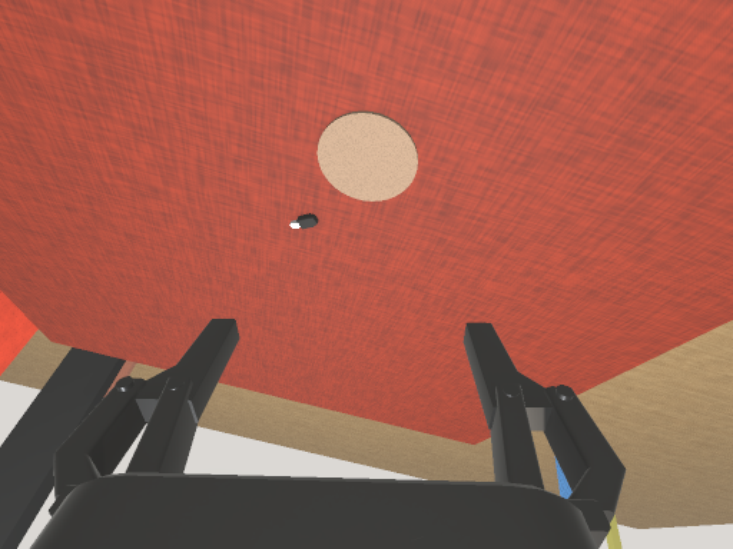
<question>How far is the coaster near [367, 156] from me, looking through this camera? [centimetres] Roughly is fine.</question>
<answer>37 cm</answer>
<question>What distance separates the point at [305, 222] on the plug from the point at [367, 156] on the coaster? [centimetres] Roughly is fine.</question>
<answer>12 cm</answer>
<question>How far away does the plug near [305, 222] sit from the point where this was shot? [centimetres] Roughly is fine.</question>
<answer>44 cm</answer>
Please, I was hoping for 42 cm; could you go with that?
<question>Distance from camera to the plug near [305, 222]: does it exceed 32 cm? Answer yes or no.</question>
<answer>Yes</answer>
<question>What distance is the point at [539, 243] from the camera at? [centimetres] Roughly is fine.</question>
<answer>42 cm</answer>
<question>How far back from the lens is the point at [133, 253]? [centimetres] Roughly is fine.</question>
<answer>57 cm</answer>
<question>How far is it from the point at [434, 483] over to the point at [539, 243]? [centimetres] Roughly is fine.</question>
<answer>41 cm</answer>
